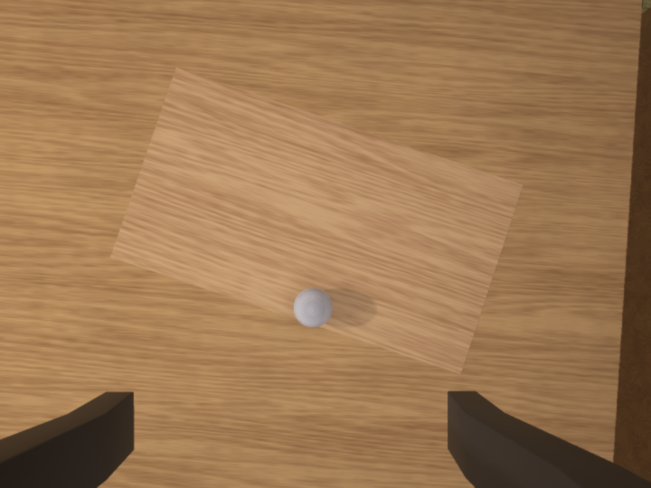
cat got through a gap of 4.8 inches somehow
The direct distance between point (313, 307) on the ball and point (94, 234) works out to 9.8 inches.
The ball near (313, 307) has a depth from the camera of 17 inches.
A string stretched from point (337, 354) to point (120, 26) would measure 16.6 inches.
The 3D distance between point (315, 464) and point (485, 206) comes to 13 inches.
